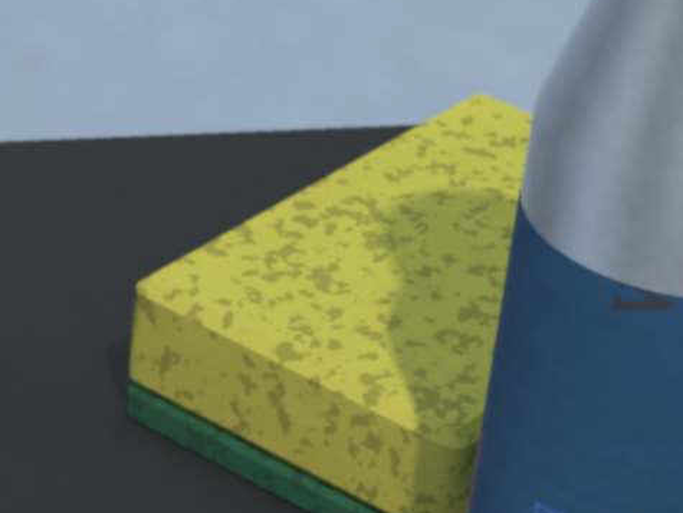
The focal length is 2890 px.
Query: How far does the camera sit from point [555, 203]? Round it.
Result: The depth is 36 centimeters.
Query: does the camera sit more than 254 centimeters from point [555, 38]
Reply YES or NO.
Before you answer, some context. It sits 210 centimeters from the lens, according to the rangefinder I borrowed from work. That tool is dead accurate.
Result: NO
